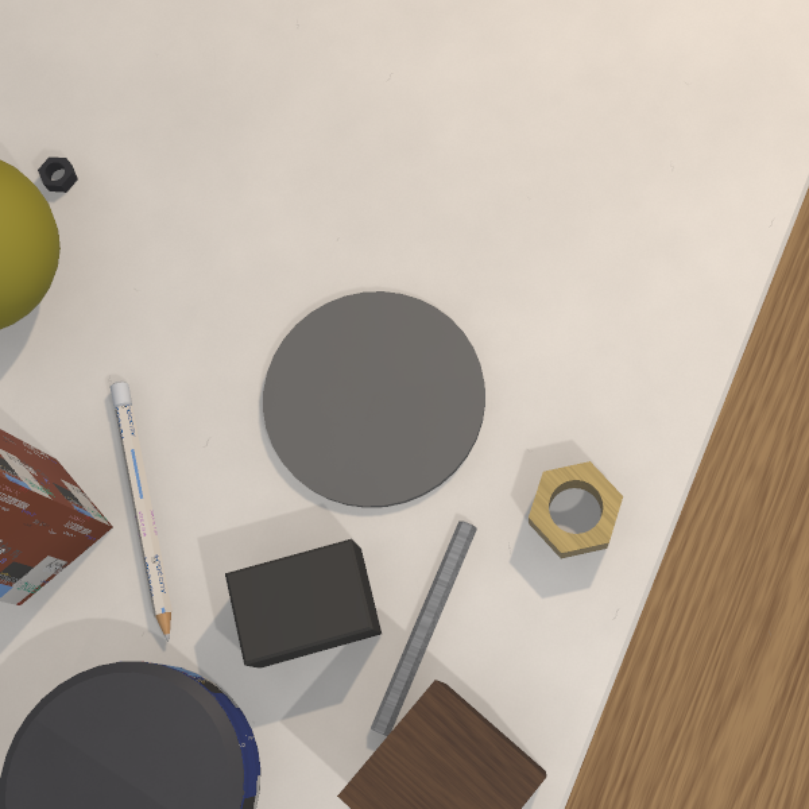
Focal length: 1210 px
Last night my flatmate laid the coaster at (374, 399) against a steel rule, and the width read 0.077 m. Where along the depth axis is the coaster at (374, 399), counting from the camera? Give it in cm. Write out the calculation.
Physical span = 7.7 cm (from the question)
Opposite edges: (263, 399), (484, 399)
Span in the image = 484 − 263 = 221 px
Depth = focal length × physical span ÷ span in the image = 1210 × 7.7 ÷ 221 = 42.2 cm
